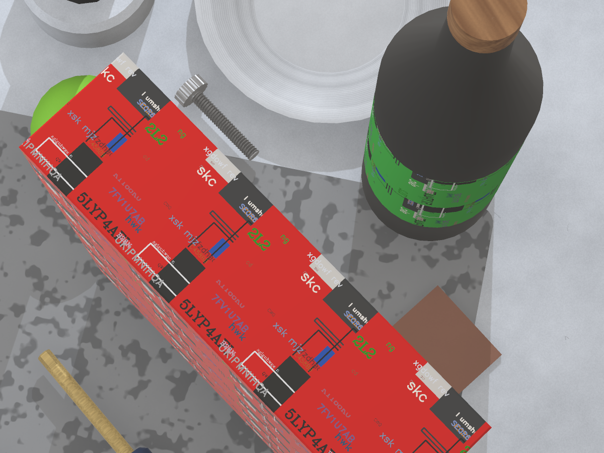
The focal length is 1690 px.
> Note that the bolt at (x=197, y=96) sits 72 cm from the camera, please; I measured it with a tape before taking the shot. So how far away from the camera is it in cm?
72 cm
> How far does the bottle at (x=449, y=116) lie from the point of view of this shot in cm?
roughly 55.9 cm
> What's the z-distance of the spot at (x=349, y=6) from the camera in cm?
roughly 73.5 cm
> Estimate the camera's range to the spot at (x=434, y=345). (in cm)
roughly 70.7 cm
